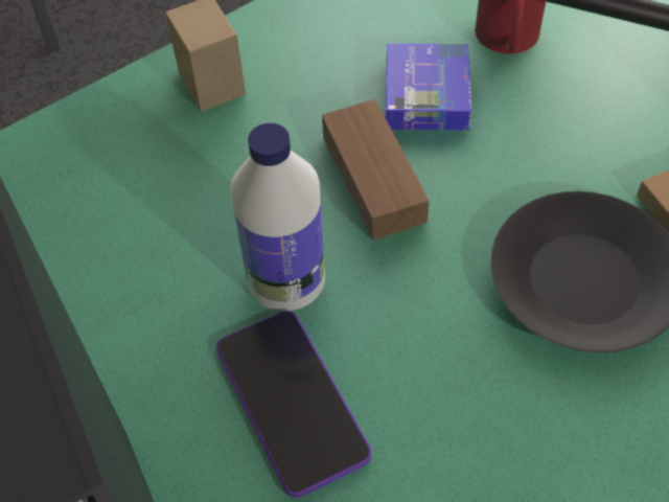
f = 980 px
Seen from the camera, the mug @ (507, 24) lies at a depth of 0.96 m.
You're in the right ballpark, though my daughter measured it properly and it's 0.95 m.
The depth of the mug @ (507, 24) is 0.95 m.
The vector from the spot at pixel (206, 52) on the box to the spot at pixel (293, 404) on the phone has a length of 0.34 m.
